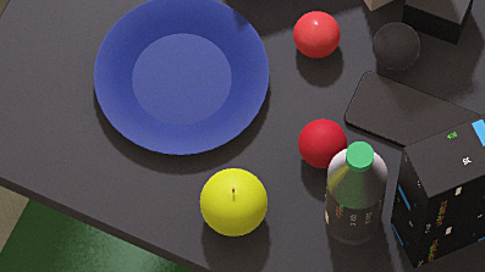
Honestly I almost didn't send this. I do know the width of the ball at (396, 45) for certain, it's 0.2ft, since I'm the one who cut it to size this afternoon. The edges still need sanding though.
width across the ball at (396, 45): 0.2ft
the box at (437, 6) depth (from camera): 8.7ft
